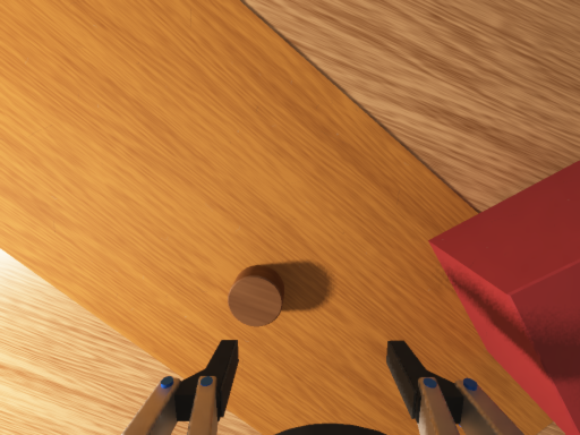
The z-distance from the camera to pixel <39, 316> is 23 cm.
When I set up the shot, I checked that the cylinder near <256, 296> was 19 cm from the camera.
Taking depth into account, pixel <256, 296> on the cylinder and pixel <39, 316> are 17.7 cm apart.
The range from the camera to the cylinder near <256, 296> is 19 cm.
